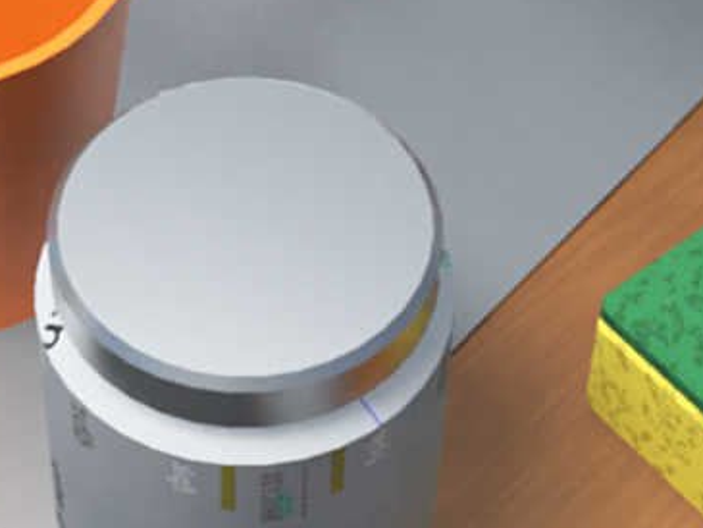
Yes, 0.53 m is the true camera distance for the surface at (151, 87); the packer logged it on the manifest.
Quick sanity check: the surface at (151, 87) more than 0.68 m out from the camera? No
